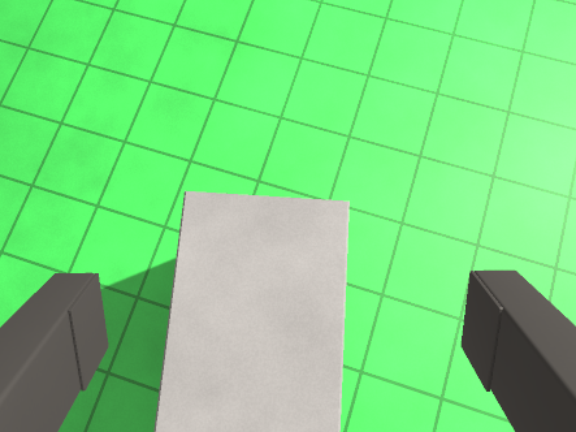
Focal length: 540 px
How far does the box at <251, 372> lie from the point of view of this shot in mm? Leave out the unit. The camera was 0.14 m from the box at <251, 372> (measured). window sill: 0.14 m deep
140
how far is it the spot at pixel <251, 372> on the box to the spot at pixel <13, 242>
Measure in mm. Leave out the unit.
128
